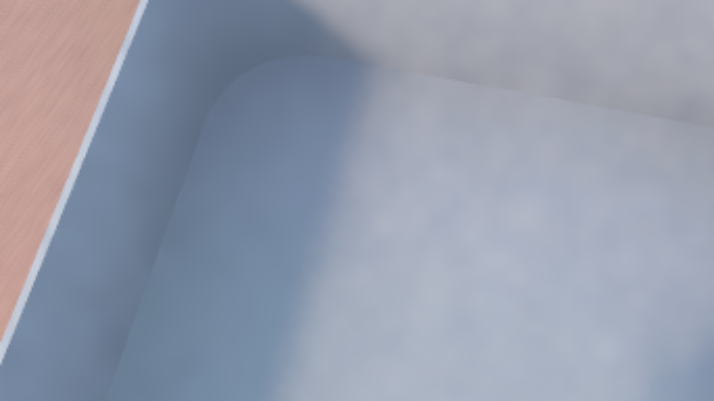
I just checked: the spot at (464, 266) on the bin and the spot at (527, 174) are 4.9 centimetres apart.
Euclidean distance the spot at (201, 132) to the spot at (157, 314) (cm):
8.3
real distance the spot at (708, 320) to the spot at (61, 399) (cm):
24.4
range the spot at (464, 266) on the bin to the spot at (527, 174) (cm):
4.9
